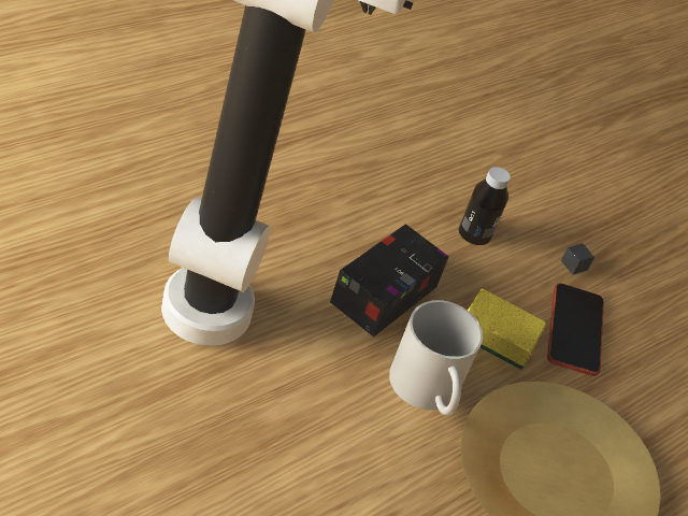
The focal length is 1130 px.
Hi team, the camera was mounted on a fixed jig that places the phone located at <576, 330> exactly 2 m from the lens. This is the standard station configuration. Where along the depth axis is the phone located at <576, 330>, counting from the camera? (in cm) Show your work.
Depth ≈ 200.0 cm, as given
There's nothing to calculate: the depth is 200.0 cm.
